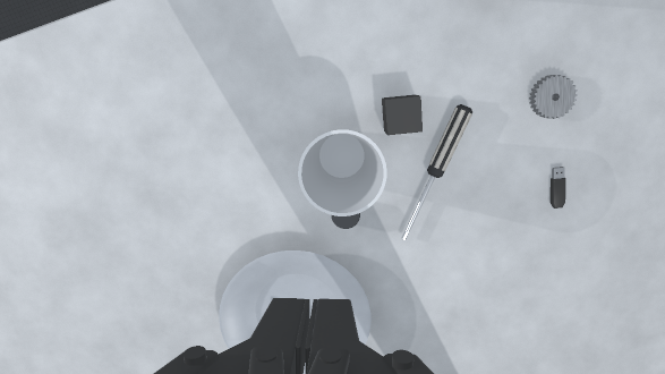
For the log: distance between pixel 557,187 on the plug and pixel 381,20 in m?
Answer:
The vector from pixel 557,187 on the plug to pixel 381,20 has a length of 0.26 m.
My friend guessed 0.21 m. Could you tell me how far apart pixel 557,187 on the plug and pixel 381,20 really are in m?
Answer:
The Euclidean distance from pixel 557,187 on the plug to pixel 381,20 measures 0.26 m.
